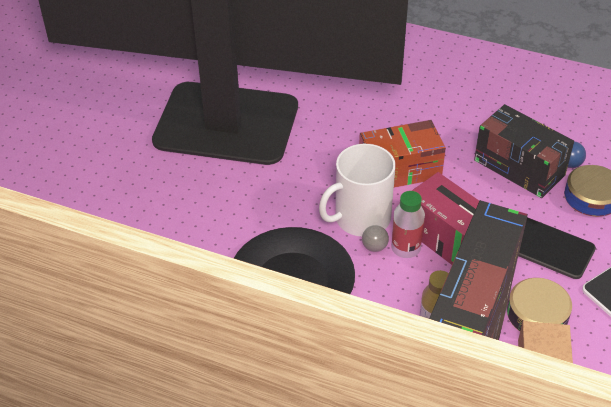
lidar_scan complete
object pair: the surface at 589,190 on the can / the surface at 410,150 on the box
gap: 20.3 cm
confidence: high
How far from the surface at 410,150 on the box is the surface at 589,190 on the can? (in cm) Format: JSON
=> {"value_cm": 20.3}
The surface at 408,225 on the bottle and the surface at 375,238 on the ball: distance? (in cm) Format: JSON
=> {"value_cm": 4.3}
